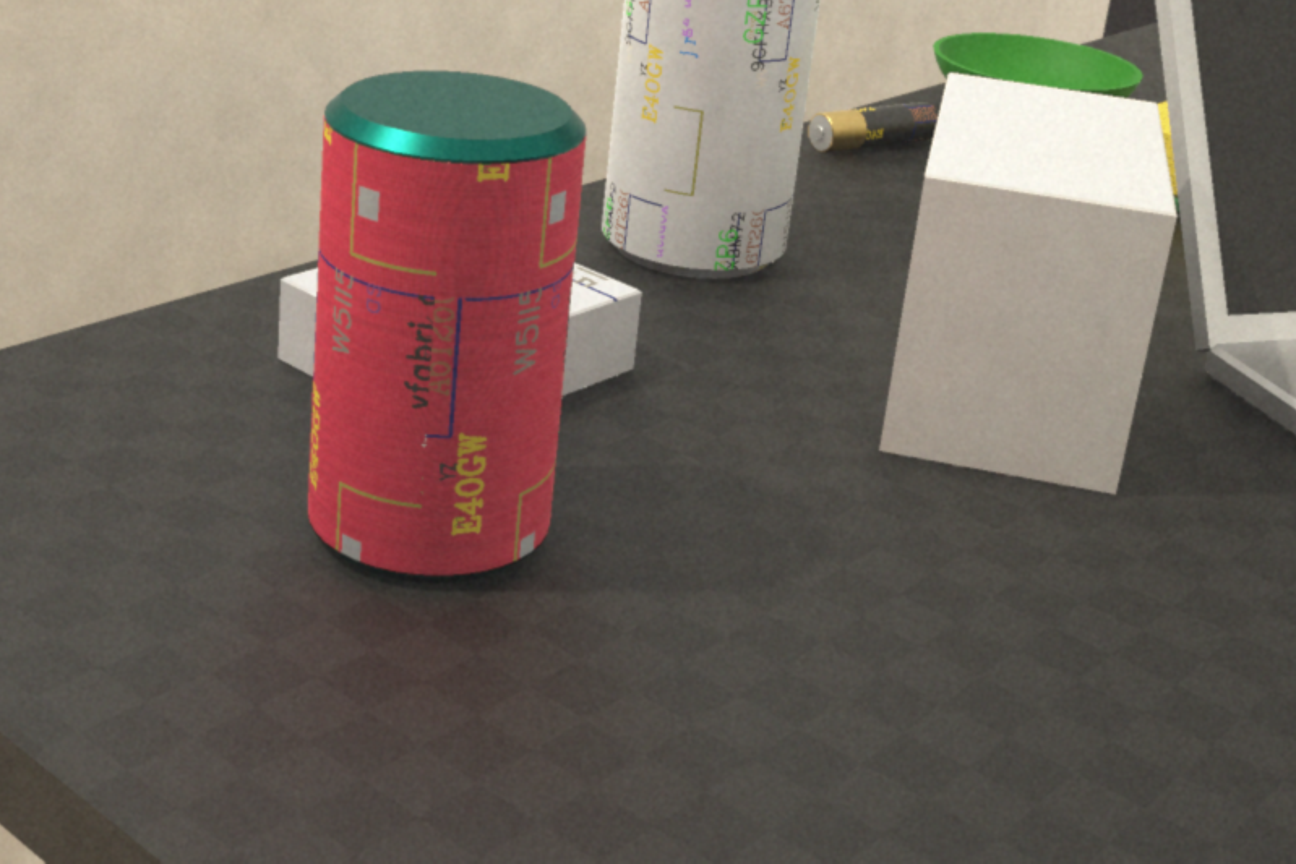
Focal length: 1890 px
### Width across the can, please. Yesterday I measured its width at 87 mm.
87 mm.

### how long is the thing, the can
181 mm.

